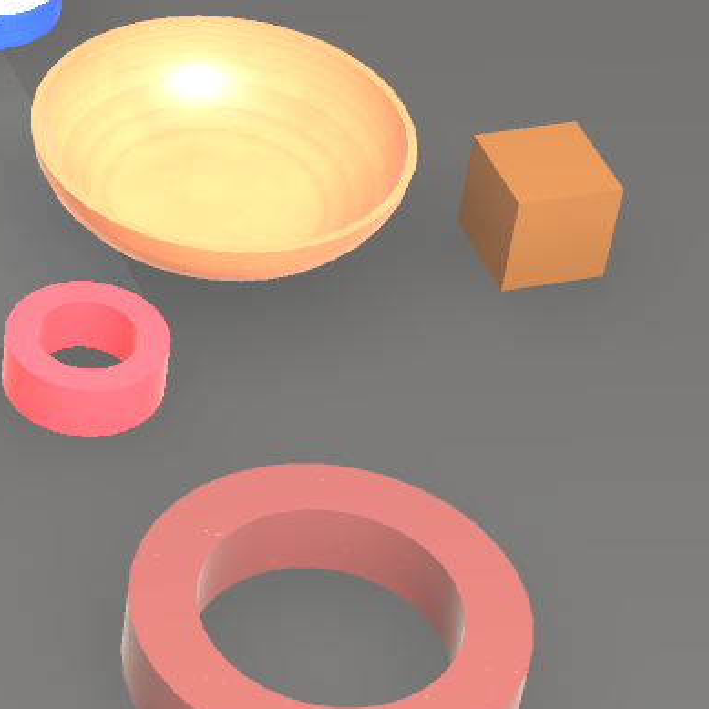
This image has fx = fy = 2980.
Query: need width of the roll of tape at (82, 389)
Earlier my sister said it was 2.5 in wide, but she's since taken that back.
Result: Approx. 2 in
